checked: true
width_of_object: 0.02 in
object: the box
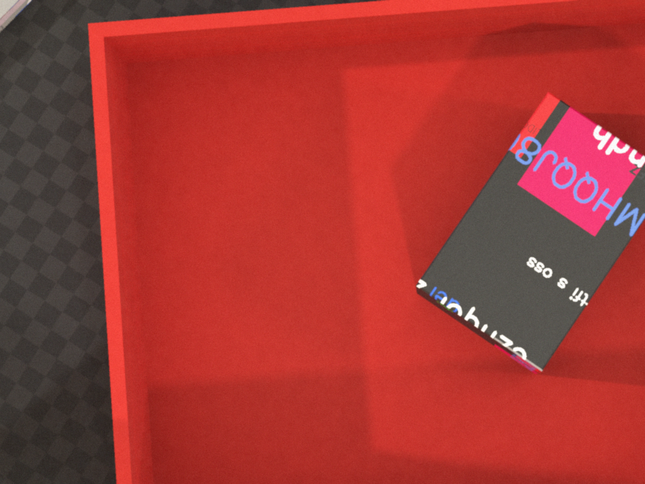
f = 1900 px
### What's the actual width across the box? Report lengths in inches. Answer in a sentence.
It looks closer to 3 in, so I'd double-check that 0.02 in.

